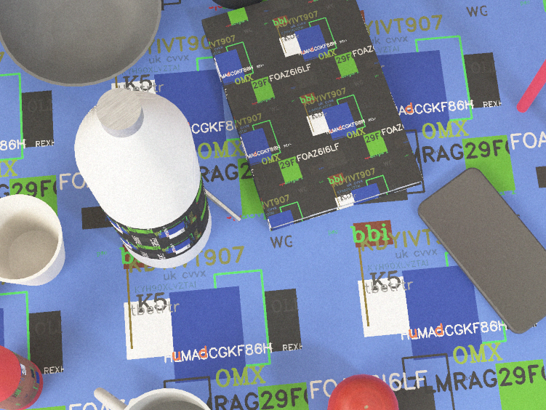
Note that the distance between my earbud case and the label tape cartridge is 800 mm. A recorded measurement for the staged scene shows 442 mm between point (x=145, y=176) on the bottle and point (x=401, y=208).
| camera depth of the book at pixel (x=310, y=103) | 1340 mm. |
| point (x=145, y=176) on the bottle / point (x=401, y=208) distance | 442 mm. |
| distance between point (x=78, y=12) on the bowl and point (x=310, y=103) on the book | 335 mm. |
